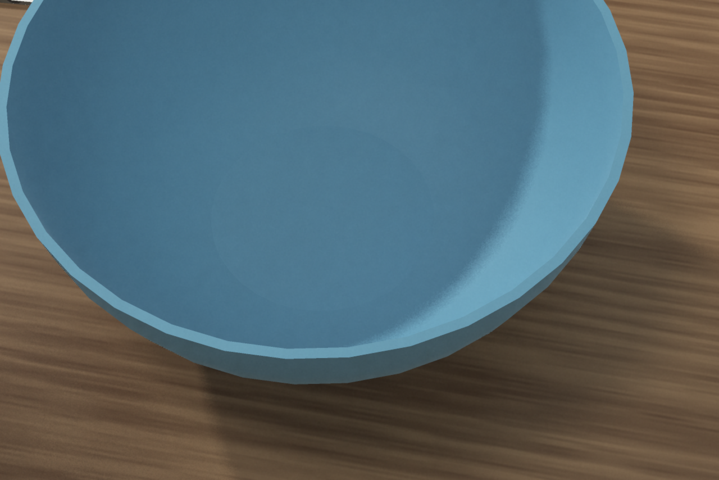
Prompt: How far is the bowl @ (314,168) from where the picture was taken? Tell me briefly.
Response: Roughly 478 mm.

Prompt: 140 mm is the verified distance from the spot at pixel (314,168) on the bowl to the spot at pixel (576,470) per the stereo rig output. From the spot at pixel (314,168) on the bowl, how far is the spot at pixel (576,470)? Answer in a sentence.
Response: It comes to 140 mm.

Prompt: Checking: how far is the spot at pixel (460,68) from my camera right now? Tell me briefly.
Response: 478 mm from the camera.

